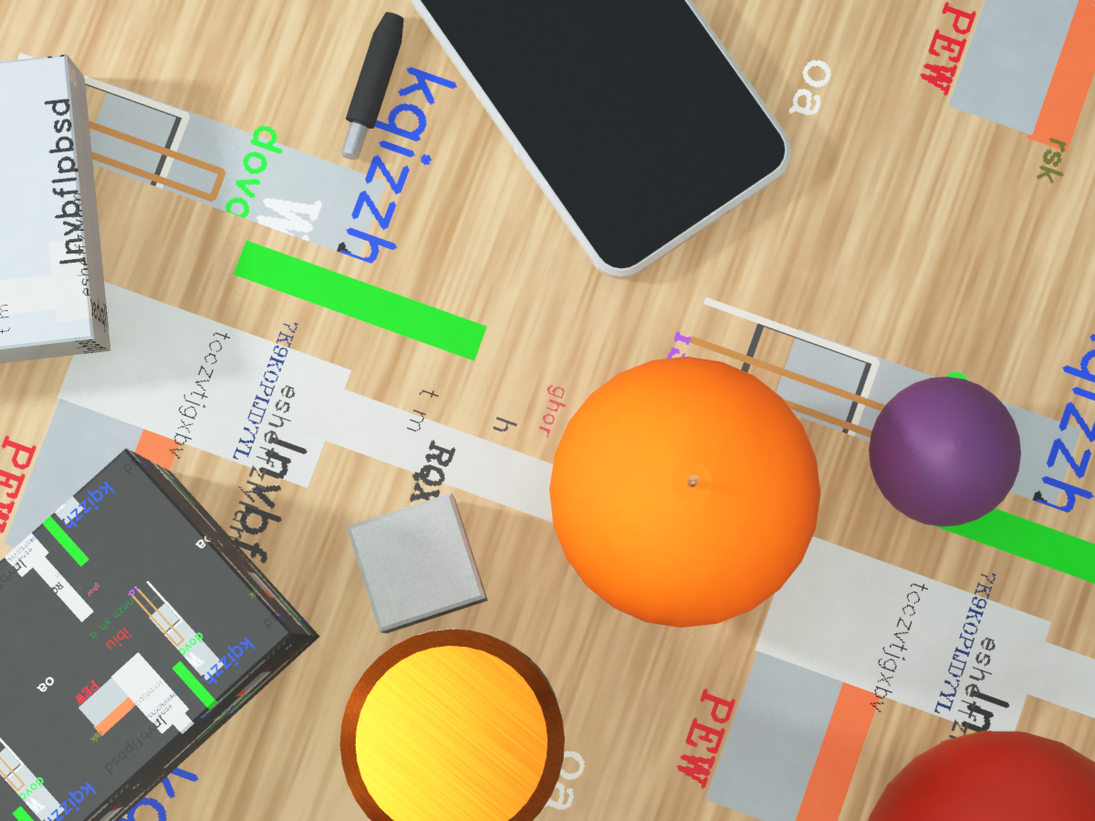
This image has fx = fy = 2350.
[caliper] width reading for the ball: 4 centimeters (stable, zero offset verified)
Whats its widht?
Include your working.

Physical size = 4.0 cm (your figure)
No estimate is needed, so the answer is 4.0 cm.
